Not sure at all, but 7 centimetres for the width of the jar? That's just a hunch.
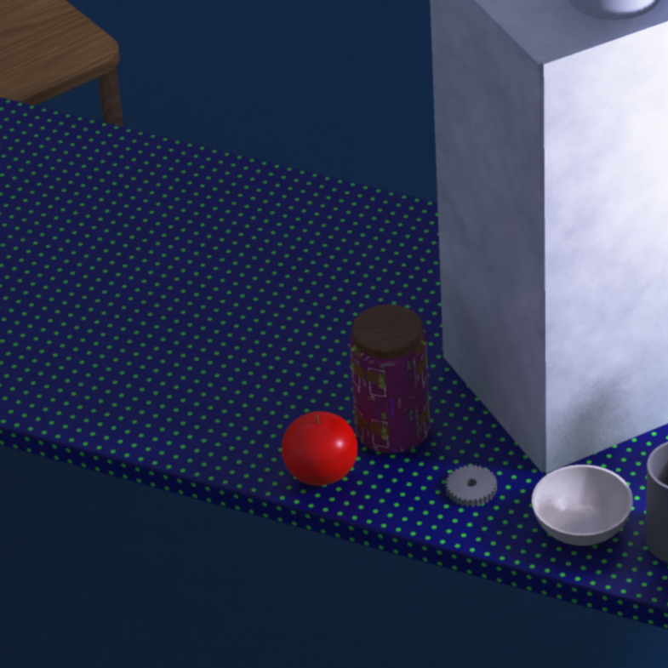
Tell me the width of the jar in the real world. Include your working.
Depth ≈ 309.1 cm
Edges: (352, 380), (427, 377)
Size in the image = √((427 - 352)² + (380 - 377)²) = 75 px
Focal length ≈ 2880 px
Physical size = depth · size in the image / focal length = 309.1 · 75 / 2880 = 8.0 cm
